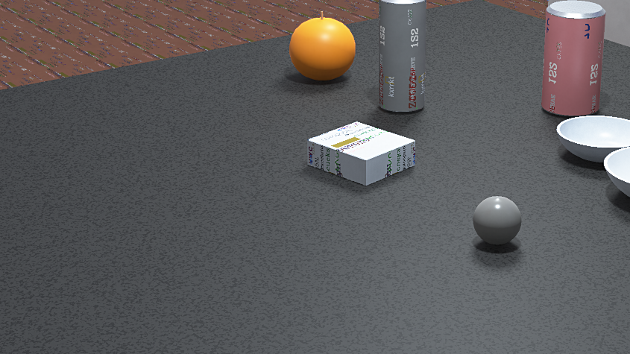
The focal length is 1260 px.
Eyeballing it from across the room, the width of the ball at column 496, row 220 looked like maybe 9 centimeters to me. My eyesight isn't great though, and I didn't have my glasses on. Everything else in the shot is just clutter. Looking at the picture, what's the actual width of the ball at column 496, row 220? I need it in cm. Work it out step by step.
Depth ≈ 110.2 cm
Opposite edges: (480, 203), (514, 236)
Size in pixels = √((514 - 480)² + (236 - 203)²) = 47 px
Real size = depth × size in pixels / focal length = 110.2 × 47 / 1260 = 4.1 cm
